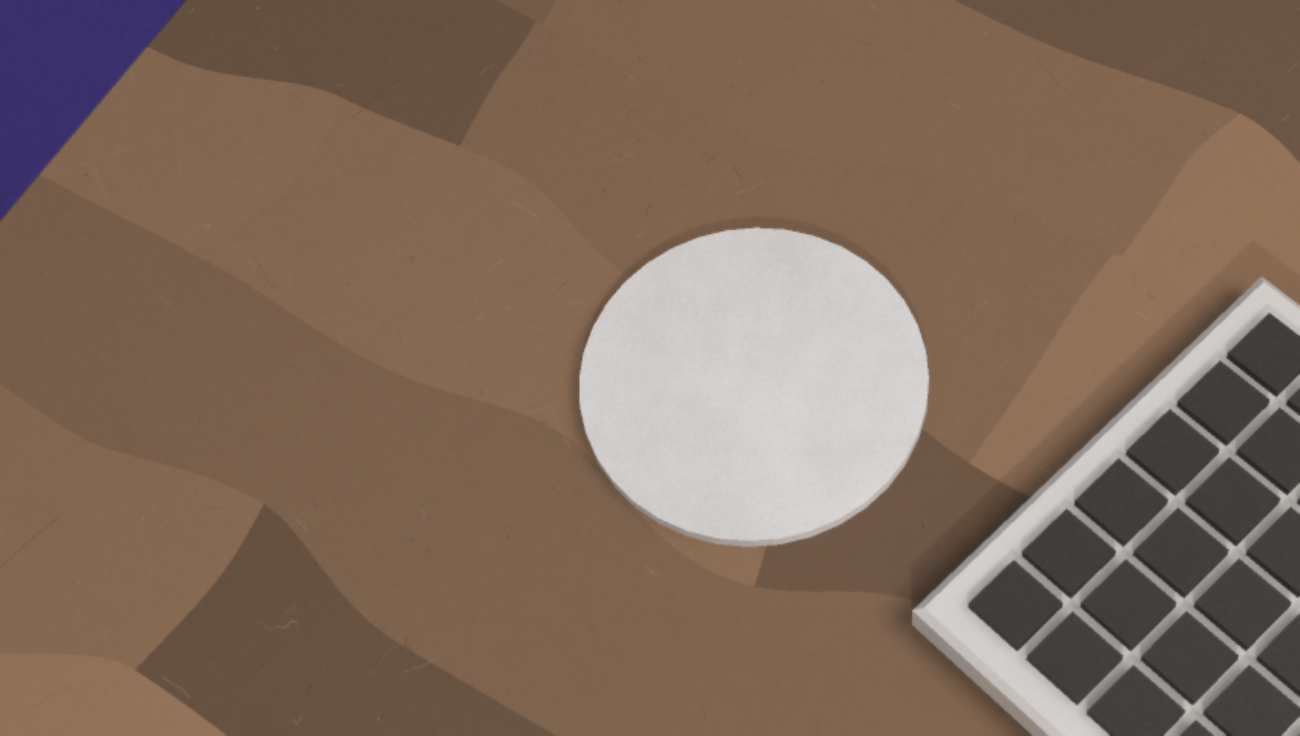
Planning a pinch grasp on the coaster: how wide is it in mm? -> 92 mm
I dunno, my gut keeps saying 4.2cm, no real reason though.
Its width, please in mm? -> 92 mm
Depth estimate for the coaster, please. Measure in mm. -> 563 mm
